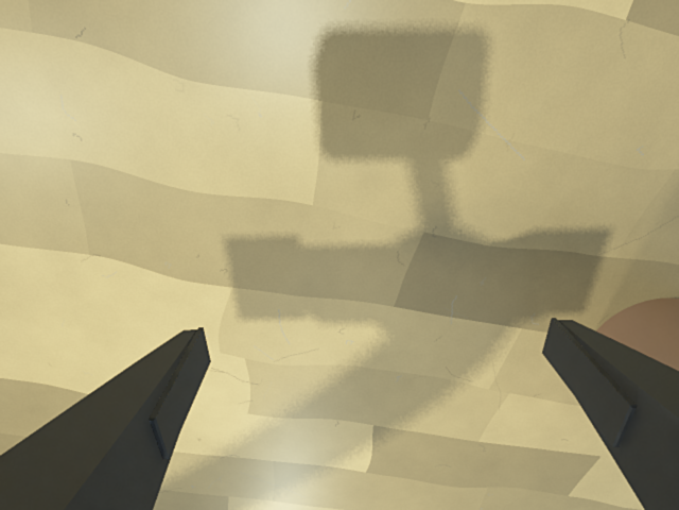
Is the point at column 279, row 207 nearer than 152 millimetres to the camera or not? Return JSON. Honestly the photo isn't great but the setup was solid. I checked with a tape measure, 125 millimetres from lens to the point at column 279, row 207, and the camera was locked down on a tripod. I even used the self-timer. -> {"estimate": true}
